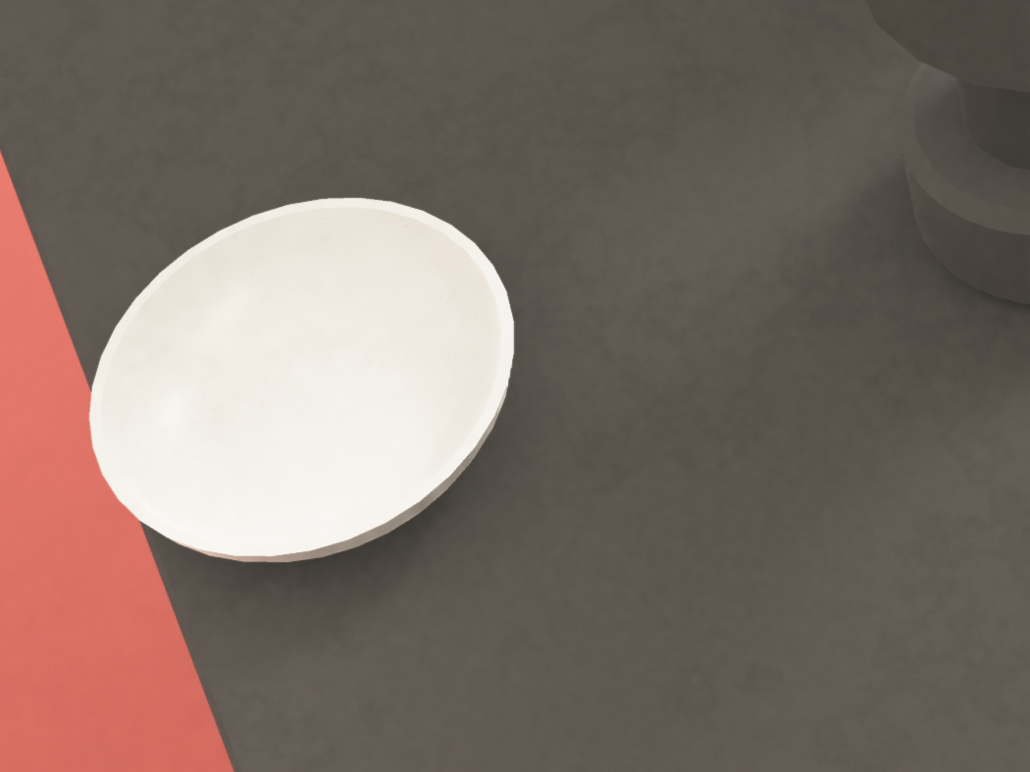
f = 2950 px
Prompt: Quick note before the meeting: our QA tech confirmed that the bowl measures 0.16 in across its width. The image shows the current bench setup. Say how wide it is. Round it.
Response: I think there's been a mix-up: it looks like 4 in, not 0.16 in.

